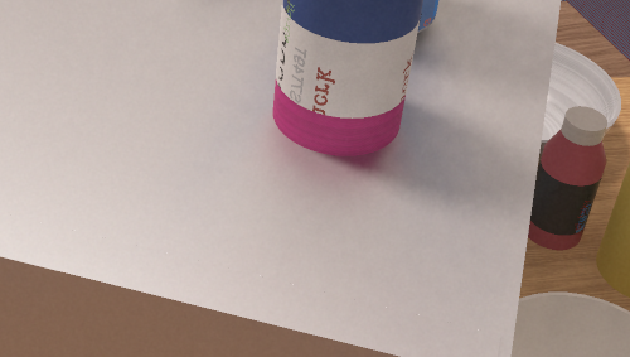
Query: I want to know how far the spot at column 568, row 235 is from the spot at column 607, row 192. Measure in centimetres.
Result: Around 9.1 centimetres.
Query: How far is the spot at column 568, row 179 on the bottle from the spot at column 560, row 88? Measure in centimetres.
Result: Around 19.5 centimetres.
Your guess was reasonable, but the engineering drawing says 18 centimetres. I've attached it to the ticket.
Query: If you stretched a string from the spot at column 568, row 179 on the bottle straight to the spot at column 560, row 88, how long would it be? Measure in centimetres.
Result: 18 centimetres.
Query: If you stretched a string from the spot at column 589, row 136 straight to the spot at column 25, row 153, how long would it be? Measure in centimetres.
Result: Around 47 centimetres.
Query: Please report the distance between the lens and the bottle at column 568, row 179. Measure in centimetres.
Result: Around 71.4 centimetres.
